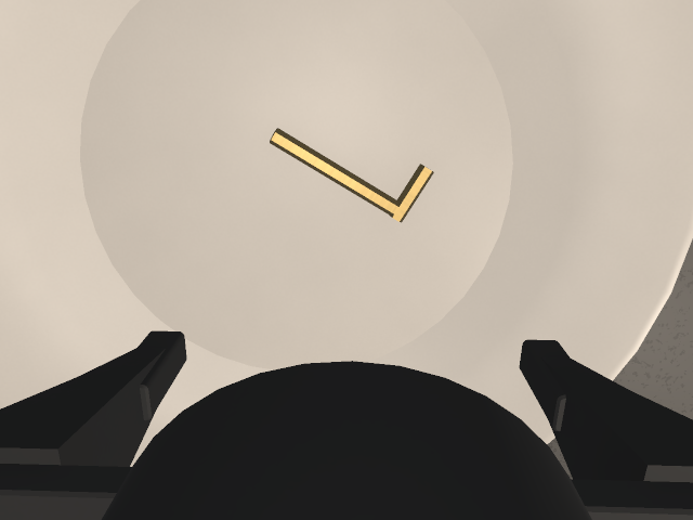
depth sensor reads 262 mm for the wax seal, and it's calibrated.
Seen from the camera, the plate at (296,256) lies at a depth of 180 mm.
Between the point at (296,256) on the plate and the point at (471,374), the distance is 76 mm.
